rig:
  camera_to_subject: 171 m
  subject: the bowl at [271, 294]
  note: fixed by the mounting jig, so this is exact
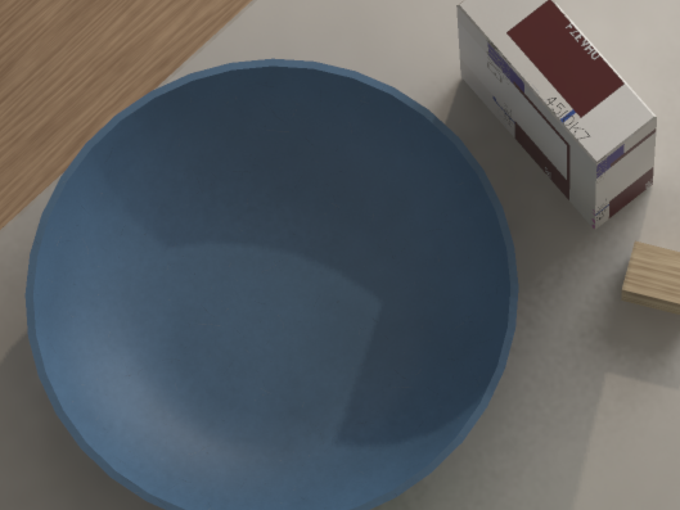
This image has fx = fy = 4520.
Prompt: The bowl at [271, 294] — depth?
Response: About 171 centimetres, going by the photo. Is 171 m a typo?

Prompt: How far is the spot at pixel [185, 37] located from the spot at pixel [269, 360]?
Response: around 78 centimetres

